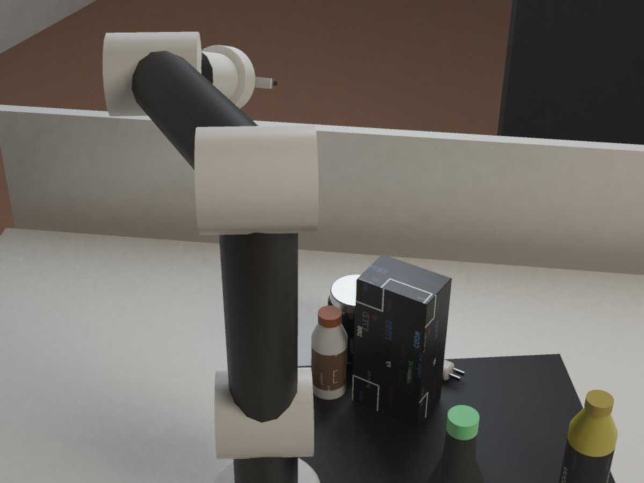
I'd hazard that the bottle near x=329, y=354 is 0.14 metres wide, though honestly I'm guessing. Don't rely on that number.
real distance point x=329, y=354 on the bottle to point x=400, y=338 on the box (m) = 0.11
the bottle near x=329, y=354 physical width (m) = 0.04
